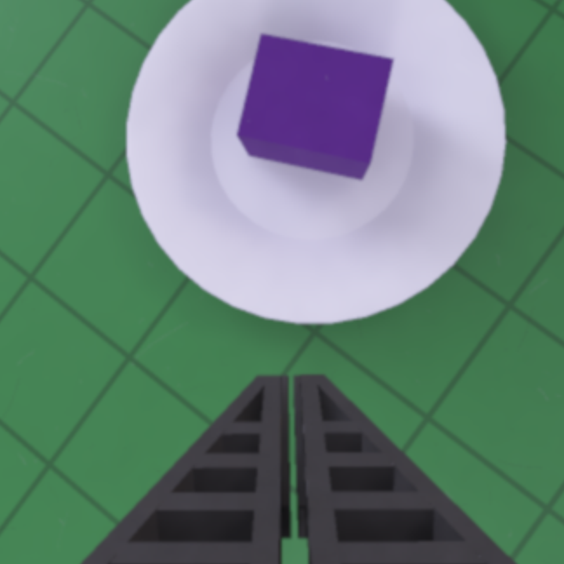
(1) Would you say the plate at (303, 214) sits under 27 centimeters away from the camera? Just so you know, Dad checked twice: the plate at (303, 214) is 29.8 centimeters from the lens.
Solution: no
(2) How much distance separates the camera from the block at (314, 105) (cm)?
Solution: approximately 24.9 centimeters
